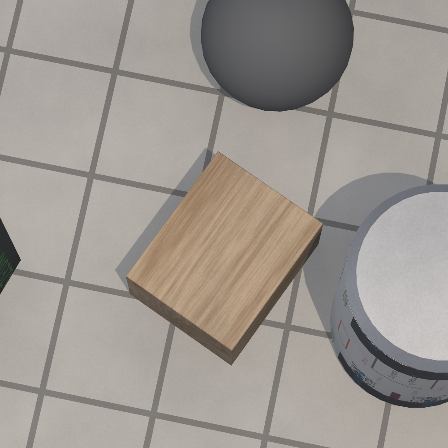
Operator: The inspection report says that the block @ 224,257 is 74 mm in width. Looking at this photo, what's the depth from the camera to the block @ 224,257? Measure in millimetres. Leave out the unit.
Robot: 957
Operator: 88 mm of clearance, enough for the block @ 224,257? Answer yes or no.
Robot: yes
